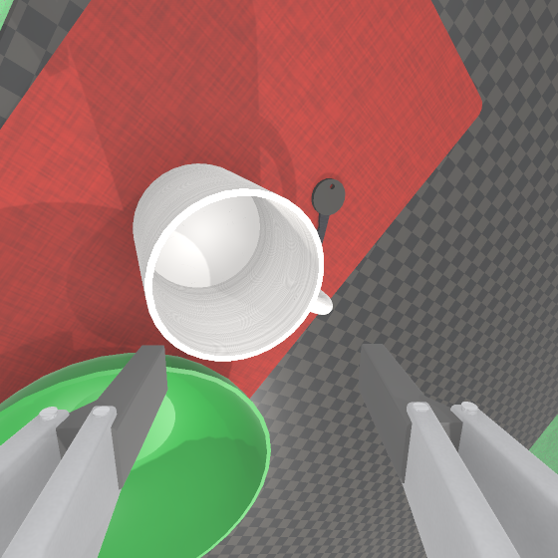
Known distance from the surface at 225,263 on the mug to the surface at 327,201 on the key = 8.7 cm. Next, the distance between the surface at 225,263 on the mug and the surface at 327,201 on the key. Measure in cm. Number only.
8.7
